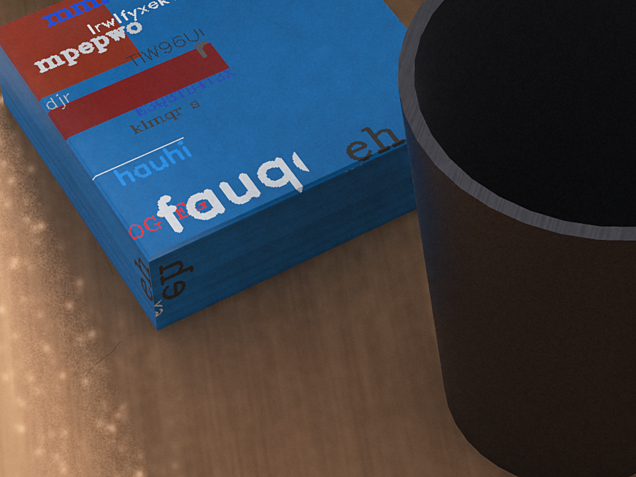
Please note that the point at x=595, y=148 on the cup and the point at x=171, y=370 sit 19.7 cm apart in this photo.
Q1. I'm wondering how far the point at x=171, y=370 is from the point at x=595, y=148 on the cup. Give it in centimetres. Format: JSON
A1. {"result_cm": 19.7}

